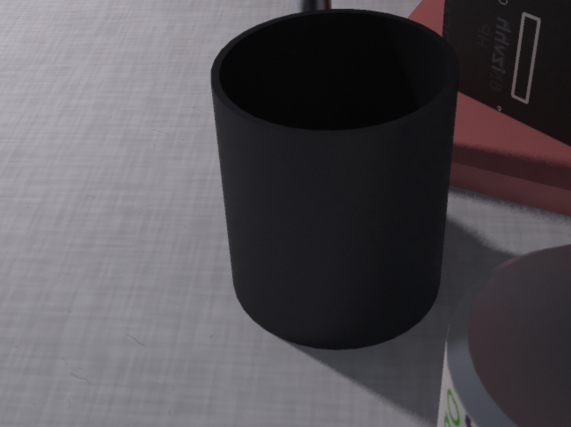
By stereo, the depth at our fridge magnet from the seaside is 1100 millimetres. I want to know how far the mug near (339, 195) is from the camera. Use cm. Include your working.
Physical span ≈ 7.9 cm
Endpoints: (222, 179), (449, 179)
Span in pixels = 449 − 222 = 227 px
Focal length ≈ 880 px
Depth = focal length × physical span / span in pixels = 880 × 7.9 / 227 = 30.6 cm
